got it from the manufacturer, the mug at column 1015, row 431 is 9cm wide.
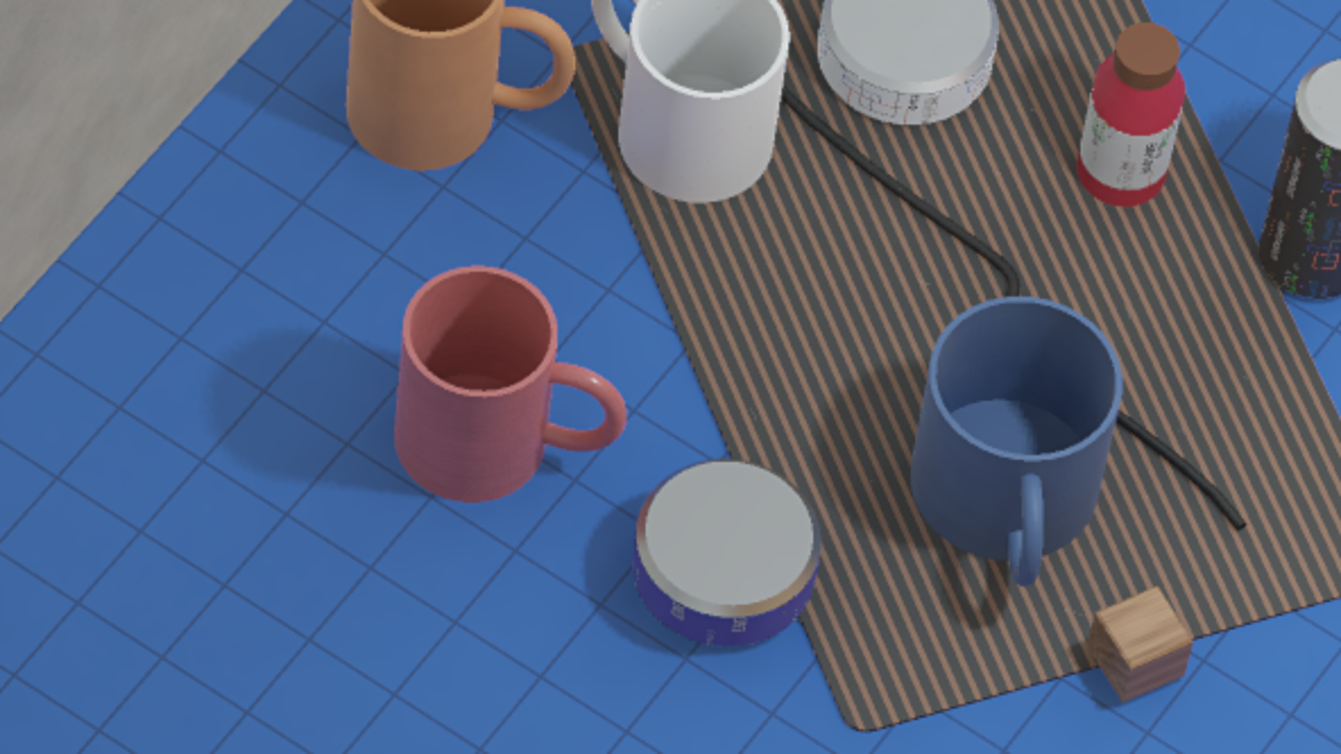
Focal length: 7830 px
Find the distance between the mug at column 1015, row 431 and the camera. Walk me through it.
Physical size ≈ 9.0 cm (your figure)
Opposite edges: (920, 416), (1105, 459)
Apparent size = sqrt((1105 - 920)^2 + (459 - 416)^2) = 190 px
Depth = focal length * physical size / apparent size = 7830 * 9.0 / 190 = 370.9 cm
